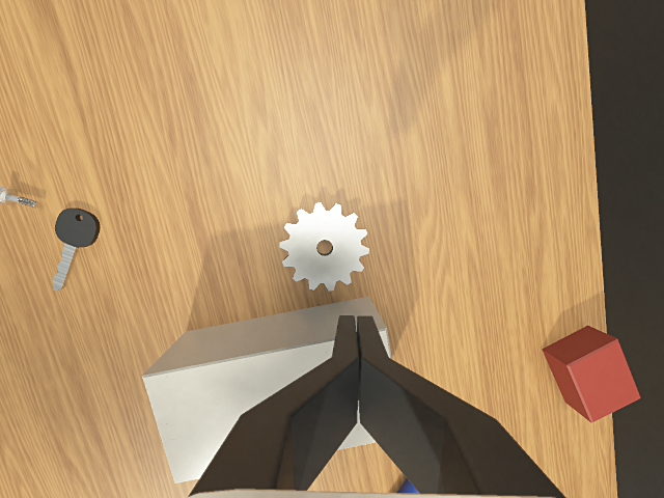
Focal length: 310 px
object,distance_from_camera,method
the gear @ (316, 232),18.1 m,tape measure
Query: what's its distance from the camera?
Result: It looks closer to 18.1 centimetres, so I'd double-check that 18.1 m.
